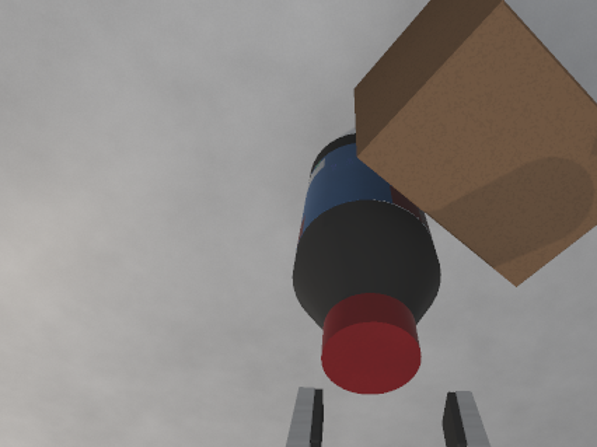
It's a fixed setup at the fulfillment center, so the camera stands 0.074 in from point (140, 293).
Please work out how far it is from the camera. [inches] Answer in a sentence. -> It looks closer to 11.8 in, so I'd double-check that 0.074 in.
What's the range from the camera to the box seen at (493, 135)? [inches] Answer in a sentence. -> The camera is 5.3 in from the box seen at (493, 135).
